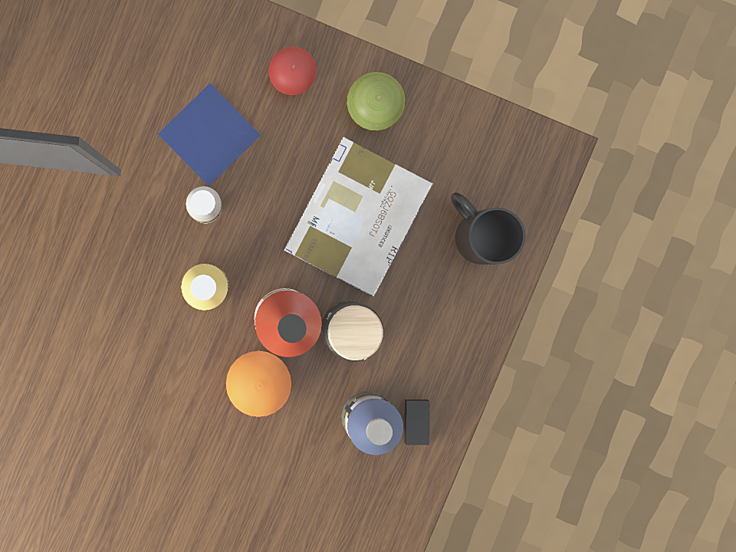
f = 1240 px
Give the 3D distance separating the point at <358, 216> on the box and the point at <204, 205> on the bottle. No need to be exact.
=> I get 21 cm.
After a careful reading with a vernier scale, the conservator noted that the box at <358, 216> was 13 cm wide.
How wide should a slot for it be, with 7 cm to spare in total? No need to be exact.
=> That comes to 20 cm.
